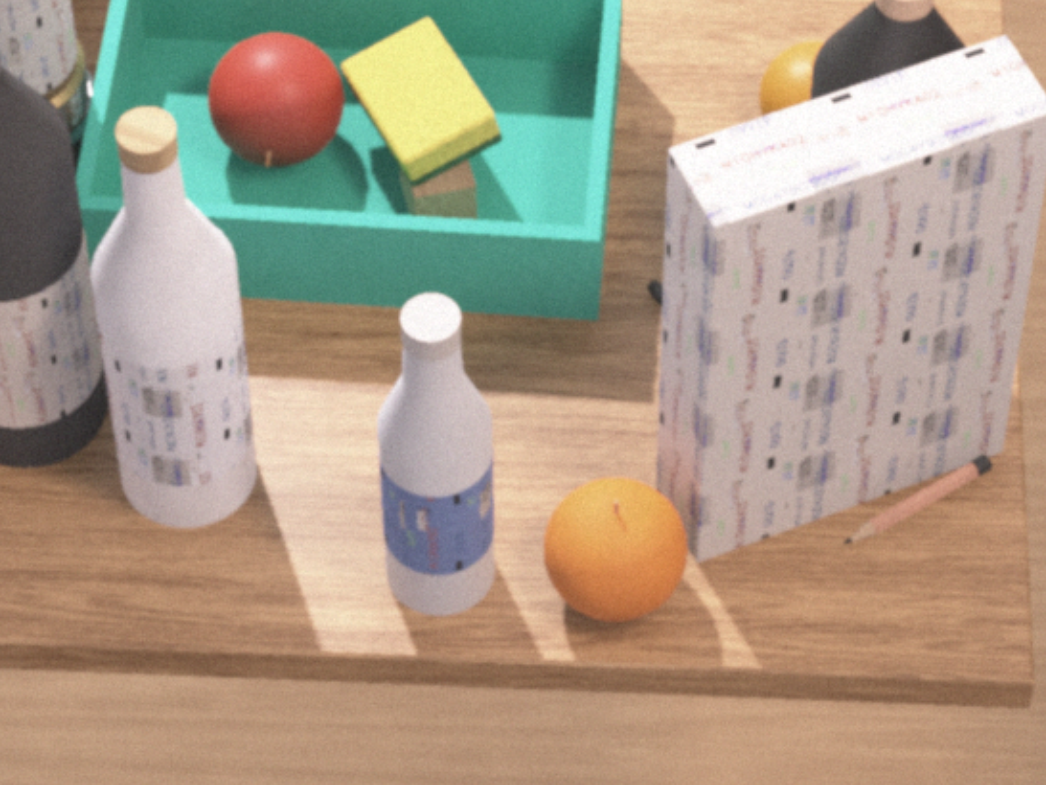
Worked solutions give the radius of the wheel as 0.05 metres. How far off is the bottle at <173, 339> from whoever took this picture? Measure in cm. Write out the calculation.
Real size ≈ 7.5 cm
Edges: (98, 327), (240, 306)
Size in the image = sqrt((240 - 98)^2 + (327 - 306)^2) = 144 px
Focal length ≈ 3890 px
Depth = focal length * real size / size in the image = 3890 * 7.5 / 144 = 202.6 cm
